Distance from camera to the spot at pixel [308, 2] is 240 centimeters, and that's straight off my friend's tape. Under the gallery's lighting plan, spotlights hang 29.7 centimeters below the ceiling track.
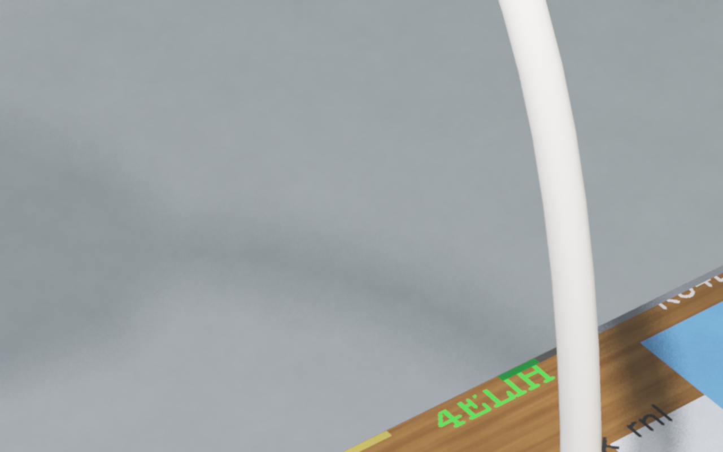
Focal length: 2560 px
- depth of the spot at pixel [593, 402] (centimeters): 79.1
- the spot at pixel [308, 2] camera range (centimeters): 240
